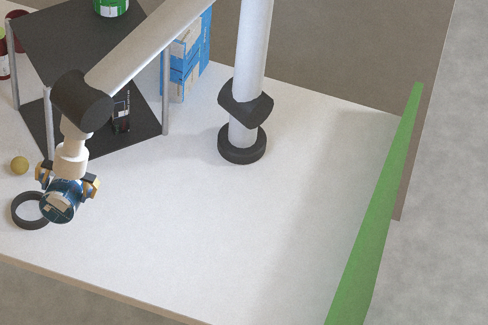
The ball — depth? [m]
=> 3.17 meters
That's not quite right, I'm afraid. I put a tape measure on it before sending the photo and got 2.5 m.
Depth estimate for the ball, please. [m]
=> 2.5 meters
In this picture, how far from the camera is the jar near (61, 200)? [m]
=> 2.2 meters
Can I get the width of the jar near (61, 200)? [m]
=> 0.06 meters
